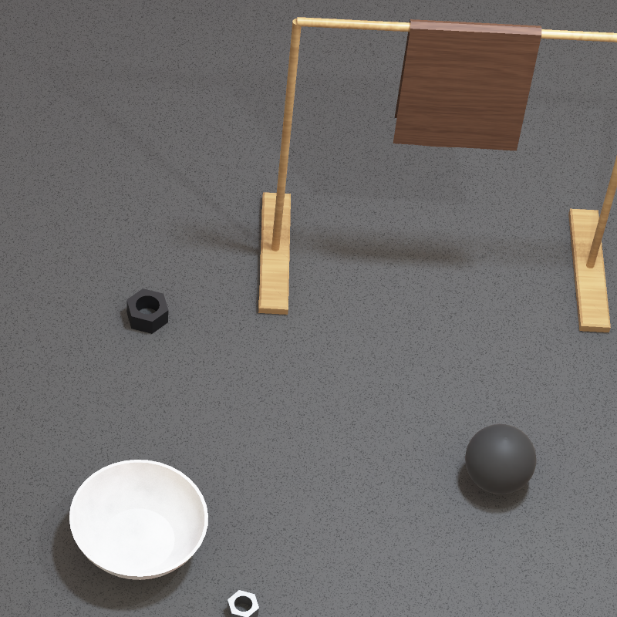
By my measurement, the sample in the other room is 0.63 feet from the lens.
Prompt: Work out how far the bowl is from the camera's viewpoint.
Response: 6.3 feet.

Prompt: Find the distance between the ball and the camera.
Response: That's 6.2 feet.

